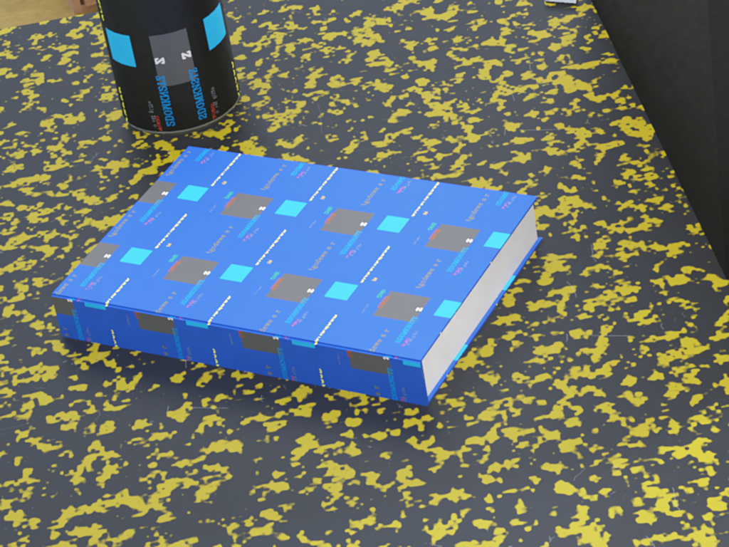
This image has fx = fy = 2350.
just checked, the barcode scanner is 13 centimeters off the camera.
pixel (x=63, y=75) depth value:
134.8 centimeters
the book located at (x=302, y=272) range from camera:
110.5 centimeters
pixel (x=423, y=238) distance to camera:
111.3 centimeters
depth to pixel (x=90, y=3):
304.1 centimeters
